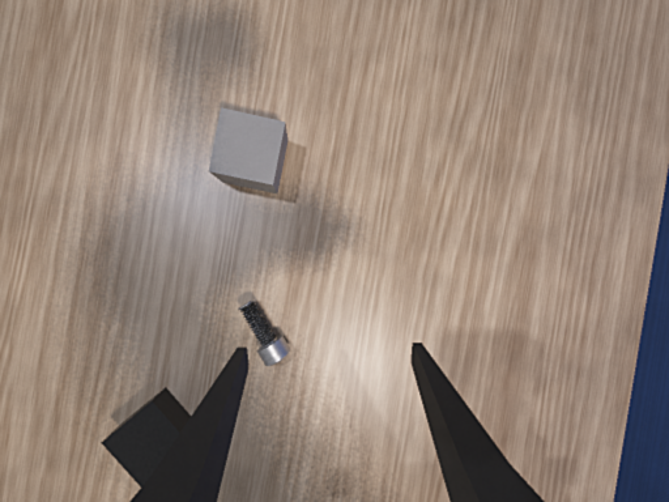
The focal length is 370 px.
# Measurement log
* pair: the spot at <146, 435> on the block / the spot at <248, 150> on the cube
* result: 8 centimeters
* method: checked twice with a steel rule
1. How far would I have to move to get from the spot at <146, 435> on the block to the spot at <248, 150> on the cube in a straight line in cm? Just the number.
8
